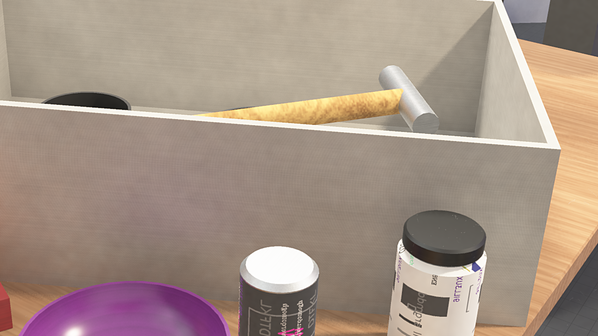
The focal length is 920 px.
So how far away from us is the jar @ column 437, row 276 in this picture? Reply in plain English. Approximately 0.672 metres.
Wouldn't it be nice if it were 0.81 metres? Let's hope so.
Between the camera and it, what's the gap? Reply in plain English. 0.672 metres, roughly.
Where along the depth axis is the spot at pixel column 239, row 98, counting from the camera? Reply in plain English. Approximately 1.141 metres.
